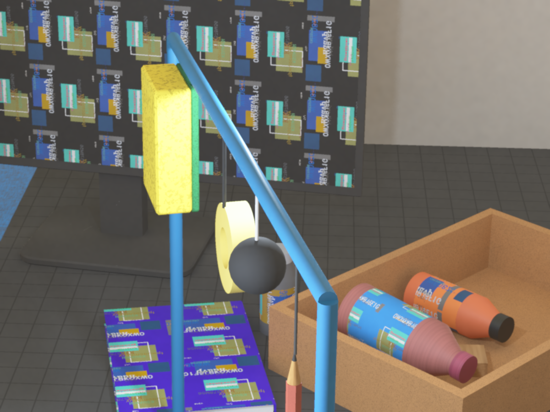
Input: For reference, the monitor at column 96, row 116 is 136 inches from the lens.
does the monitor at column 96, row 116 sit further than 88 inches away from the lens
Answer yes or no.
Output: yes
